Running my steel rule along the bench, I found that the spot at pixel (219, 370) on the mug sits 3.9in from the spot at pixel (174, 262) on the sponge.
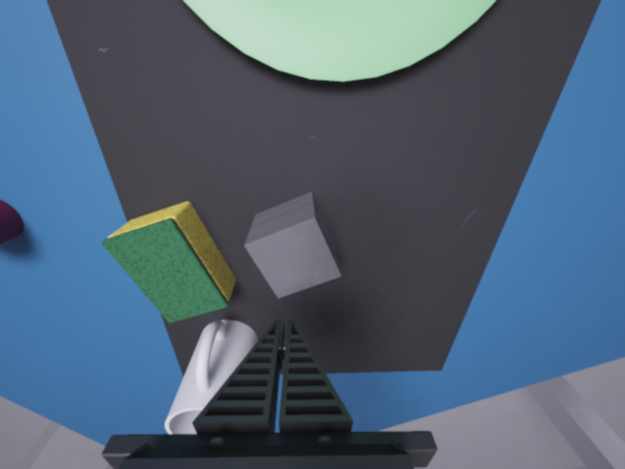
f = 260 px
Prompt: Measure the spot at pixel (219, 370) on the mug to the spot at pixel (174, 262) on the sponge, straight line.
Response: 3.9in

